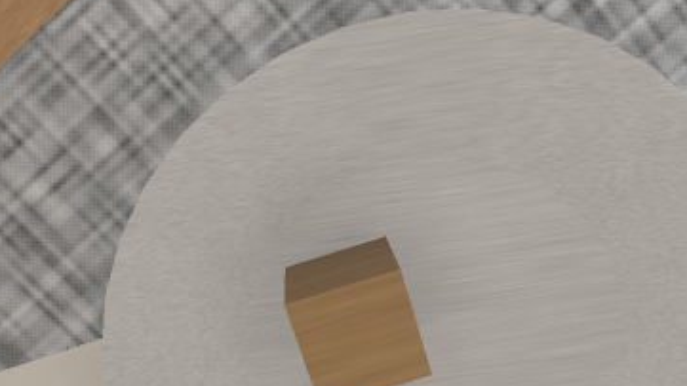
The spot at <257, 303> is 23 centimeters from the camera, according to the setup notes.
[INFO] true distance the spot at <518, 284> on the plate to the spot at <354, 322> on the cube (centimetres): 6
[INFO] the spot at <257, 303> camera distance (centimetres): 23
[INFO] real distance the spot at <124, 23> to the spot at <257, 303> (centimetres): 9
